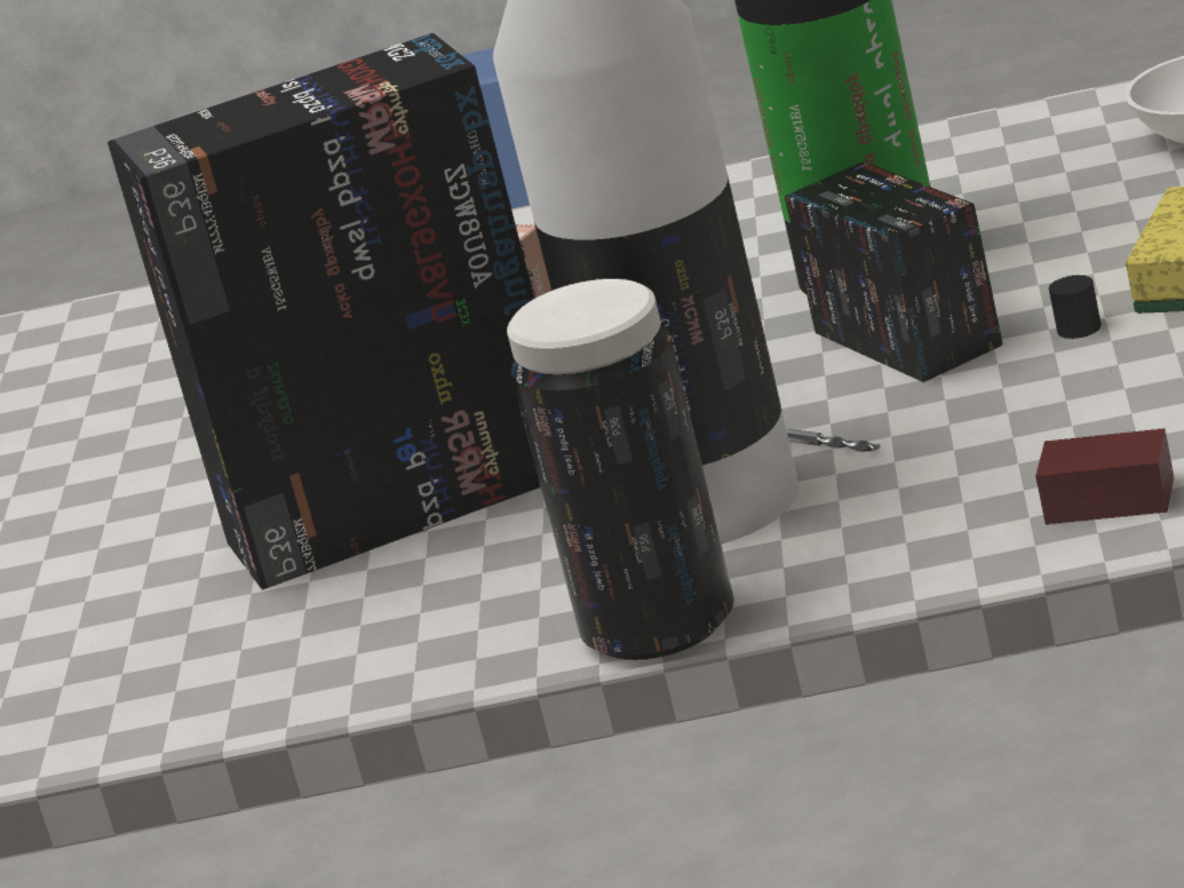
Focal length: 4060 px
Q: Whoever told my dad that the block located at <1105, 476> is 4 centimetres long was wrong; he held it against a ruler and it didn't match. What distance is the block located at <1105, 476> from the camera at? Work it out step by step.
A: True size ≈ 5.8 cm
Edges: (1038, 483), (1172, 469)
Size in the image = √((1172 - 1038)² + (483 - 469)²) = 135 px
Distance from the camera = focal length · true size / size in the image = 4060 · 5.8 / 135 = 174.4 cm
